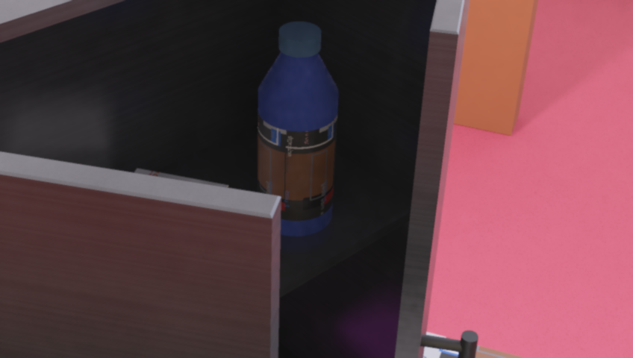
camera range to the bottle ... 77.3 cm.
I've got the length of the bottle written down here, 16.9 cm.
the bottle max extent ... 16.9 cm.
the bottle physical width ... 5.8 cm.
